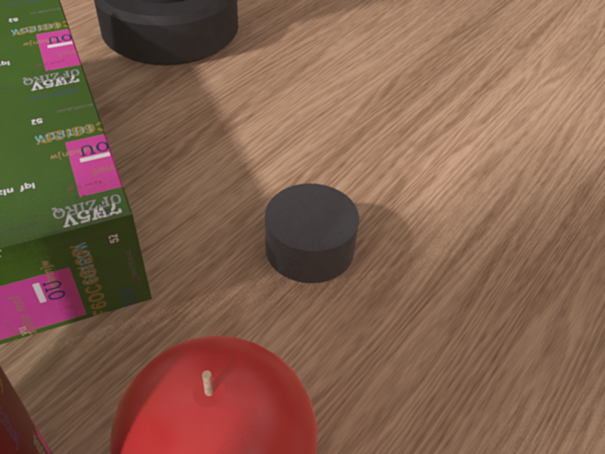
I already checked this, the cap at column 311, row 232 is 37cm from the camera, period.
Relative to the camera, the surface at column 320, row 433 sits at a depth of 32cm.
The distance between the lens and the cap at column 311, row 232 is 37cm.
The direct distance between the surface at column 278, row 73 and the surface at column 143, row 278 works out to 25cm.
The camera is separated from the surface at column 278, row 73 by 53cm.
